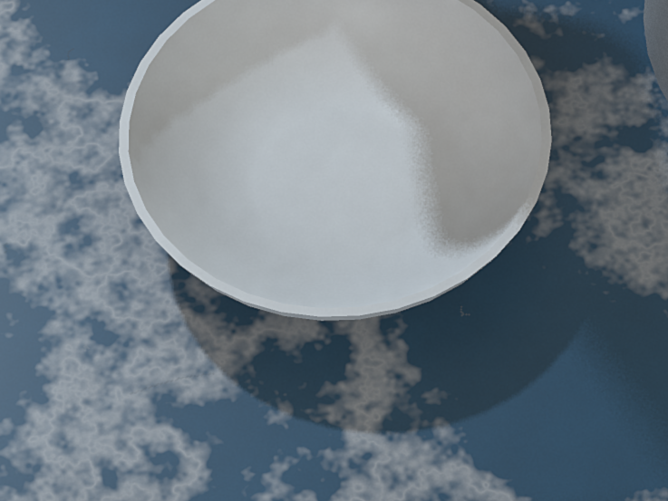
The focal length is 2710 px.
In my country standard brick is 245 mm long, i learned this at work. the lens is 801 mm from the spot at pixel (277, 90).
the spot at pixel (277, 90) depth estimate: 801 mm.
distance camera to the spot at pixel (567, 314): 764 mm.
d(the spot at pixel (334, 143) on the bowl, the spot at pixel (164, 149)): 51 mm.
